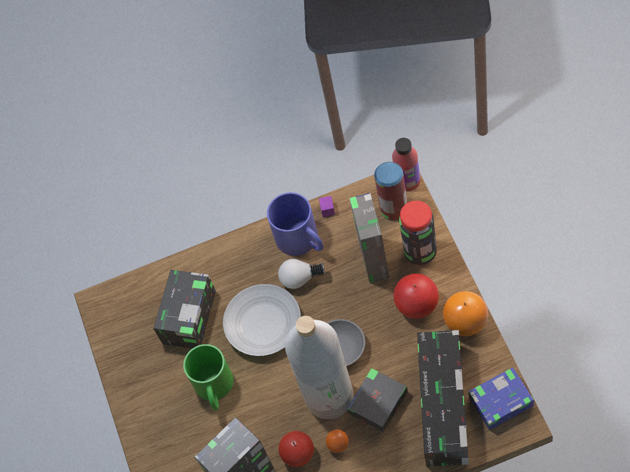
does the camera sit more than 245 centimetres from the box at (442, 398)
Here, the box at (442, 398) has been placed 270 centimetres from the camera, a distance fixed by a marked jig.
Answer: yes
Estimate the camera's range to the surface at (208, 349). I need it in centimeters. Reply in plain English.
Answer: The scene depth at the surface at (208, 349) is 282 centimetres.
